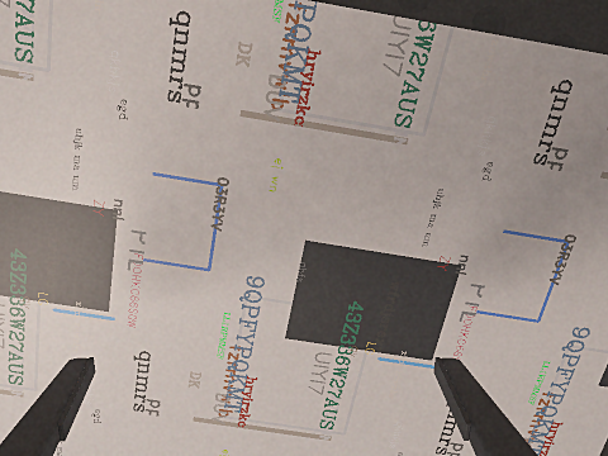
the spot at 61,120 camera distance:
188 mm
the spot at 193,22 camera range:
180 mm
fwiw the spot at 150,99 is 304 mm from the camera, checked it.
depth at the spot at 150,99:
304 mm
